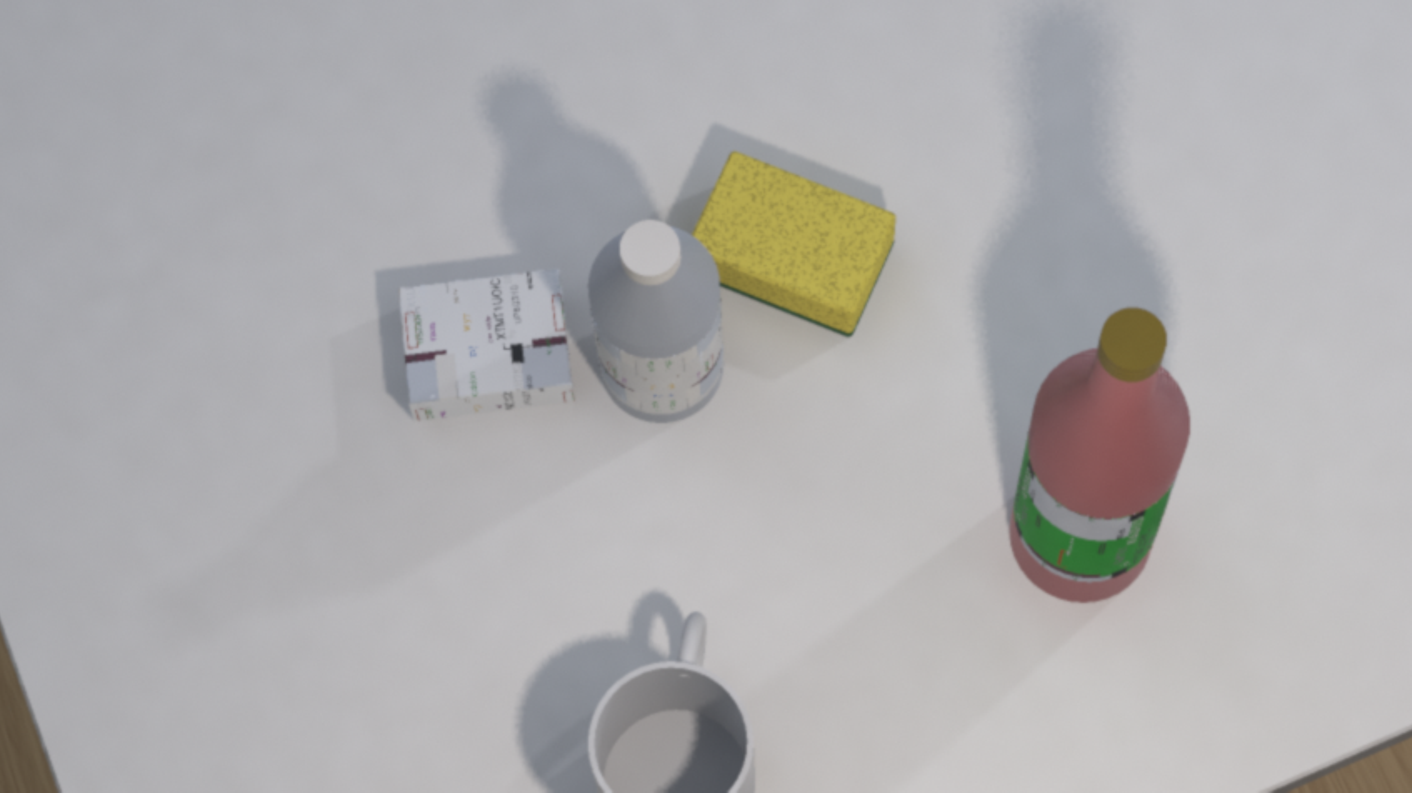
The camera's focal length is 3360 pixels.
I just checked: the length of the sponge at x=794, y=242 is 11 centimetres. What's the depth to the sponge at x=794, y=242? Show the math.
Physical size ≈ 11.0 cm (as stated)
Endpoints: (704, 208), (877, 277)
Apparent size = √((877 - 704)² + (277 - 208)²) = 186 px
Distance from the camera = focal length · physical size / apparent size = 3360 · 11.0 / 186 = 198.7 cm
